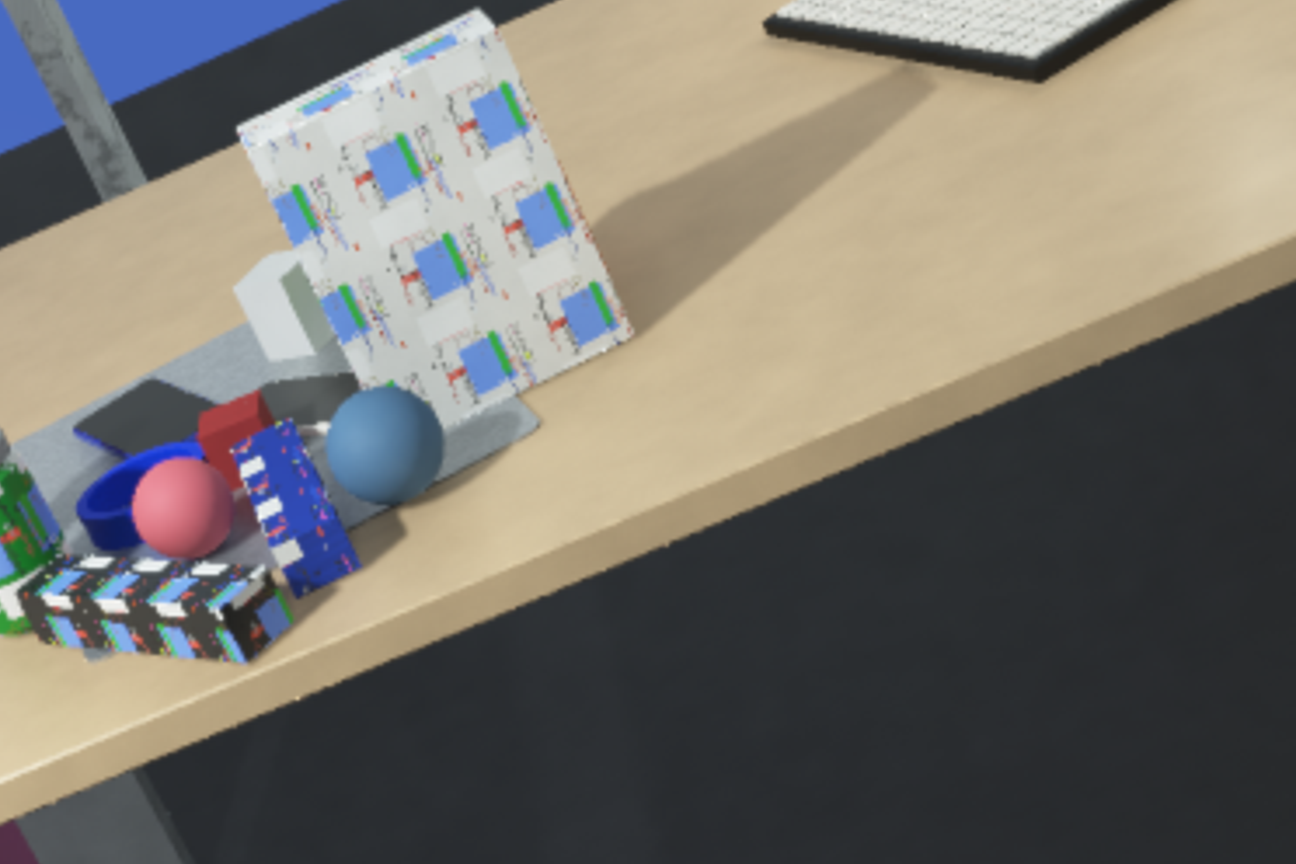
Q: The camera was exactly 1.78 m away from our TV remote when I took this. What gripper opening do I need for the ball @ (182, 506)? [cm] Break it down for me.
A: Distance: about 205.5 cm
Opposite edges: (149, 473), (218, 542)
Apparent size = sqrt((218 - 149)^2 + (542 - 473)^2) = 98 px
Focal length: about 3360 px
Actual size = distance * apparent size / focal length = 205.5 * 98 / 3360 = 6.0 cm
